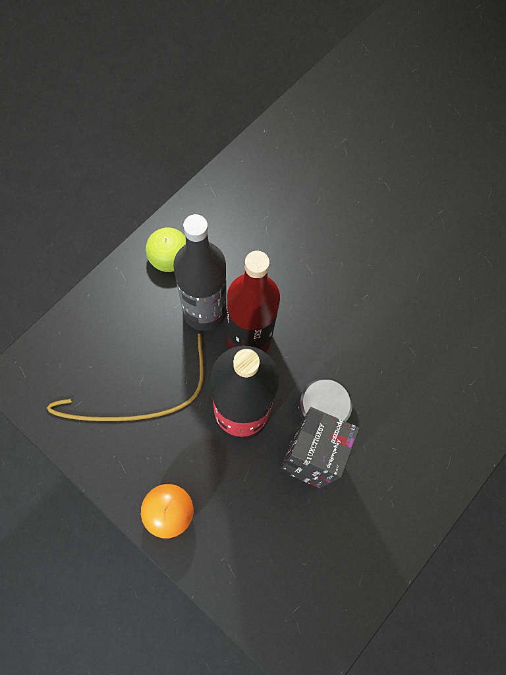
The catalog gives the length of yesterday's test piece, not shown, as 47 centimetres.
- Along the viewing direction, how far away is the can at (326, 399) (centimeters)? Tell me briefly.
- It's about 95.7 centimetres away.
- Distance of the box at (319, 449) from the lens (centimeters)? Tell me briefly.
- Depth: 77.3 centimetres.
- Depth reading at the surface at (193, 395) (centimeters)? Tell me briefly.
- Estimated at 98 centimetres.
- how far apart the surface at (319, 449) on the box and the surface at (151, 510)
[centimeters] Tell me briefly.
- Roughly 27.3 centimetres in a straight line.
